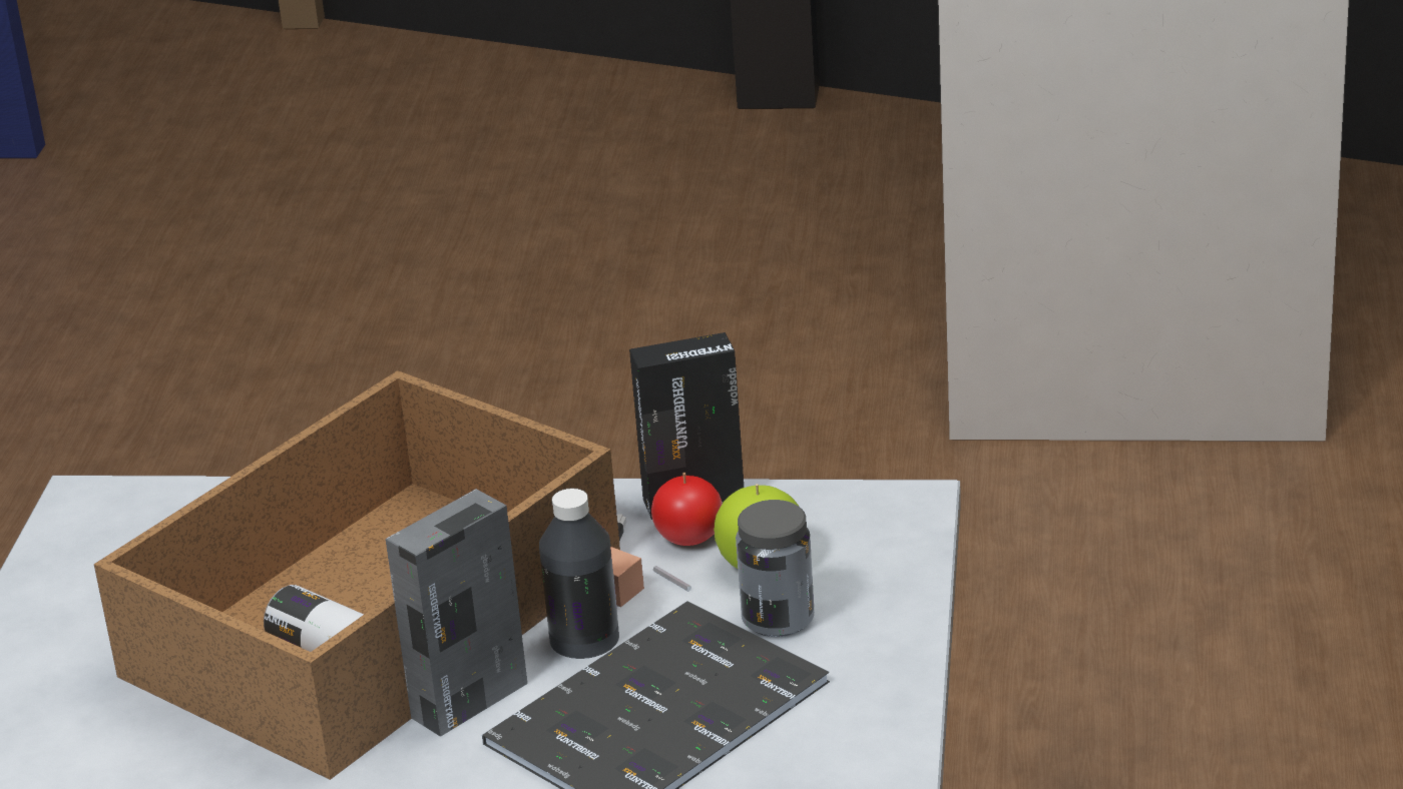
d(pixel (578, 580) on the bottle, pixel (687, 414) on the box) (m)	0.24
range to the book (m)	2.46
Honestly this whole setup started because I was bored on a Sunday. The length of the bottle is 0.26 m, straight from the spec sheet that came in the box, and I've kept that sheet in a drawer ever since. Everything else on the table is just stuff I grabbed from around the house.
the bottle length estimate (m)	0.26
